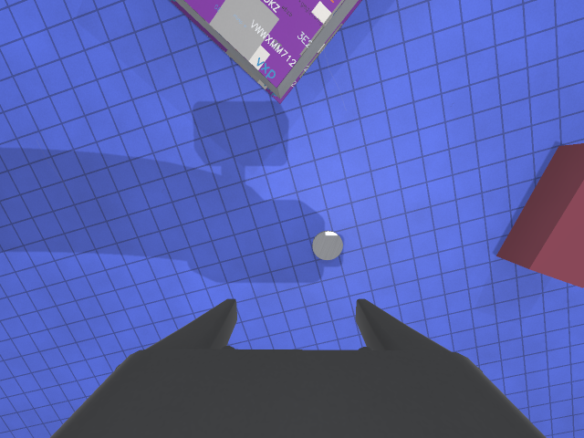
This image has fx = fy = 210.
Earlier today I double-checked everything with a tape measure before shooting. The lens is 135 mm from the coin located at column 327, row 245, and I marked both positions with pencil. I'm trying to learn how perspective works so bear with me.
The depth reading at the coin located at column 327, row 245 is 135 mm.
